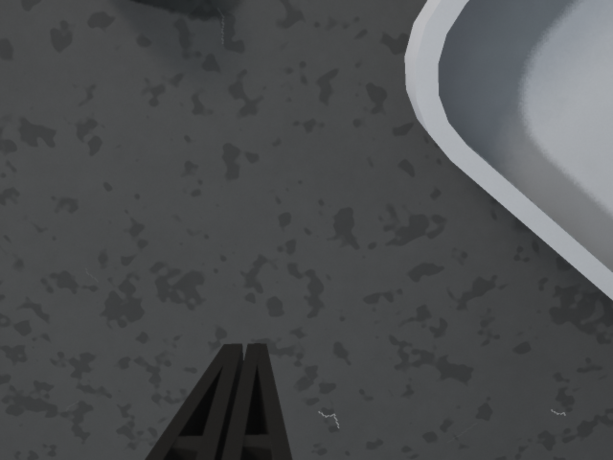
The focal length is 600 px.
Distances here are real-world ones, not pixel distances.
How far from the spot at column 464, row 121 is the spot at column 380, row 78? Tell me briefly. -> Approximately 32 millimetres.
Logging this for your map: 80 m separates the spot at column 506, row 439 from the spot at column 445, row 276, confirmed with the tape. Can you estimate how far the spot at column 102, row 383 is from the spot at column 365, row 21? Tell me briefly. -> 177 millimetres or so.
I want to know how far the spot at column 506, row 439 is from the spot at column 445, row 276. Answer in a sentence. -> I think there's been a mix-up: it looks like 80 millimetres, not 80 m.
